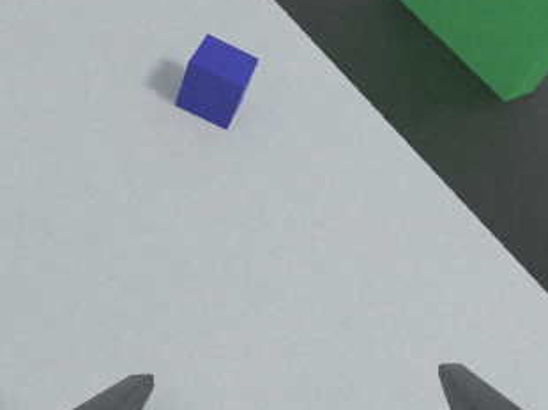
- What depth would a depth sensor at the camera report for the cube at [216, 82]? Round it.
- 28 cm.
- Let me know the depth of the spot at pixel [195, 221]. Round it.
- 25 cm.
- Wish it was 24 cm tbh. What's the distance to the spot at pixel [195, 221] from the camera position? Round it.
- 25 cm.
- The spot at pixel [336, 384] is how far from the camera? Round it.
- 23 cm.
